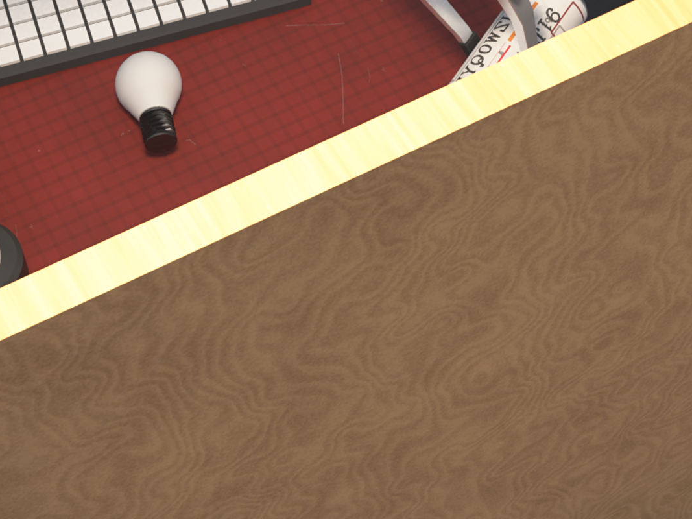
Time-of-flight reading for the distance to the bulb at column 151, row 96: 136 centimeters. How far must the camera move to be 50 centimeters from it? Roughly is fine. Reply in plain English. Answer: It works out to 86 centimeters.
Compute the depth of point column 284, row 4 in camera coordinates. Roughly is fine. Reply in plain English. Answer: 144 centimeters from the camera.
